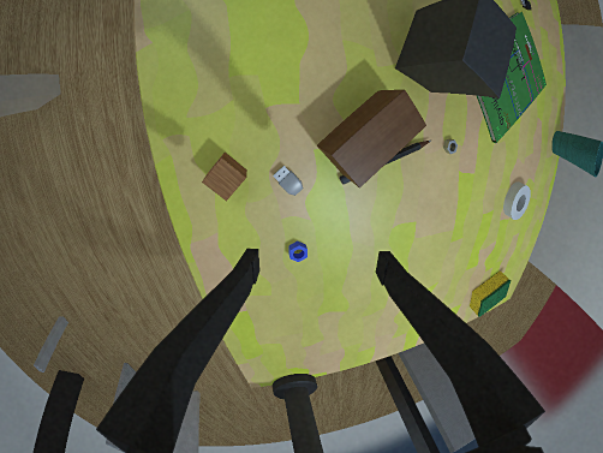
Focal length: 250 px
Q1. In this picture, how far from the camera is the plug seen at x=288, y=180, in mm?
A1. 229

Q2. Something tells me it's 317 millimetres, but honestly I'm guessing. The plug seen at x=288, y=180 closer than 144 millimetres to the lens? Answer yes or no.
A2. No

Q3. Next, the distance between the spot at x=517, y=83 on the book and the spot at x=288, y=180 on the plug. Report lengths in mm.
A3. 357

